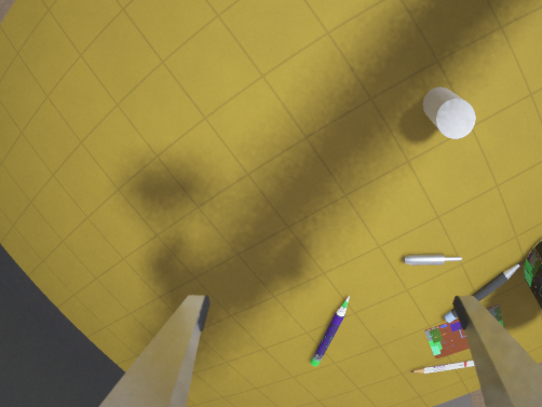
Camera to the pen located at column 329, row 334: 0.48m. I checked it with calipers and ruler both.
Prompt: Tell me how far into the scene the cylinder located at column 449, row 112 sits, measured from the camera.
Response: 0.287m

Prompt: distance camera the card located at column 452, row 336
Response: 0.465m

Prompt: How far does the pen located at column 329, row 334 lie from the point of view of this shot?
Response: 0.48m

